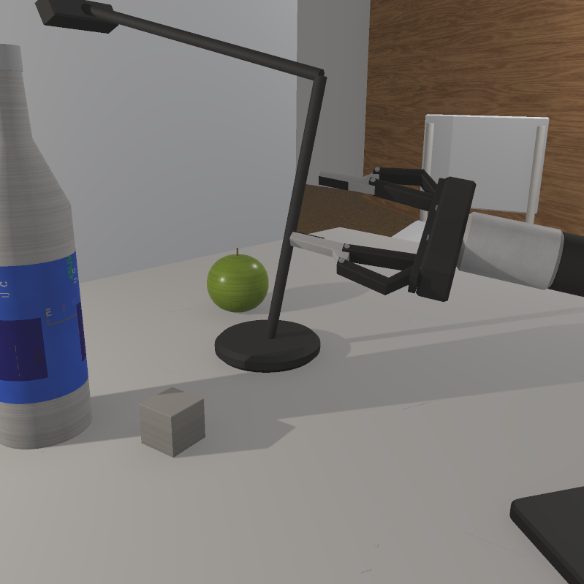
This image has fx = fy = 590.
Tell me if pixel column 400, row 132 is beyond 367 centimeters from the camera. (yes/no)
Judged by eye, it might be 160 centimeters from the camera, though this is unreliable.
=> yes
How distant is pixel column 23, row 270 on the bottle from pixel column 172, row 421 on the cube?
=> about 15.6 centimeters
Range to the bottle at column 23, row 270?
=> about 43.5 centimeters
